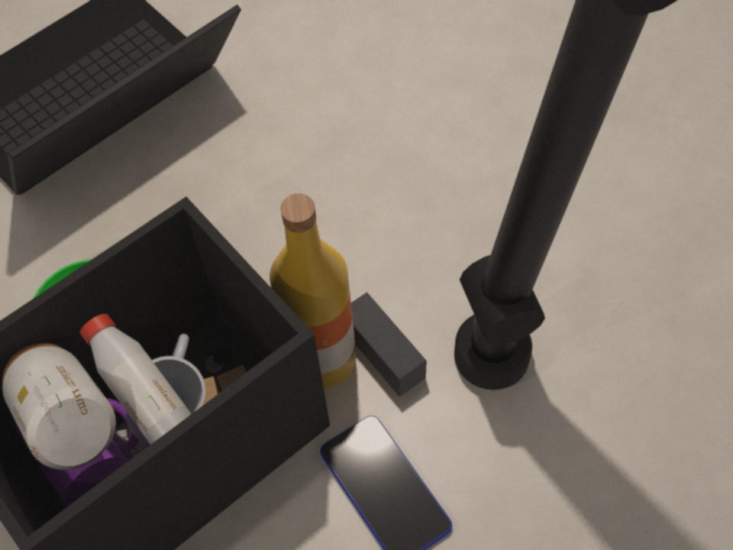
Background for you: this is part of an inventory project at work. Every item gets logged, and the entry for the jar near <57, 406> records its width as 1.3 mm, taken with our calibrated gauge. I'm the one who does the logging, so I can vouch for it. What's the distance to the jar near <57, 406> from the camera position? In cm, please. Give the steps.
1.3 mm can't be right, so I'll go by the picture.
True span ≈ 7.2 cm
Edges: (18, 425), (96, 385)
Span in pixels = √((96 − 18)² + (425 − 385)²) = 88 px
Focal length ≈ 990 px
Depth = focal length × true span / span in pixels = 990 × 7.2 / 88 = 81.0 cm
